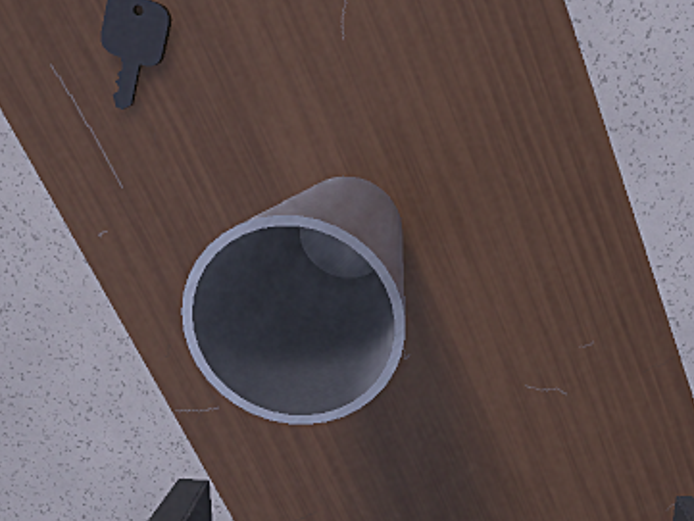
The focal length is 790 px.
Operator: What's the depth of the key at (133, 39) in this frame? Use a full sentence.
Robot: The distance from the camera to the key at (133, 39) is 32.7 cm.
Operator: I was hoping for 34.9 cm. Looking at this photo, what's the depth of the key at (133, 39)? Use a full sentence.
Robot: The camera is separated from the key at (133, 39) by 32.7 cm.
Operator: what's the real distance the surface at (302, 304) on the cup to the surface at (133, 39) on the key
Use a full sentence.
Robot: The direct distance between the surface at (302, 304) on the cup and the surface at (133, 39) on the key works out to 12.4 cm.
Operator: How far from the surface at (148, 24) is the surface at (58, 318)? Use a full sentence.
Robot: From the surface at (58, 318) to the surface at (148, 24) it is 13.8 cm.
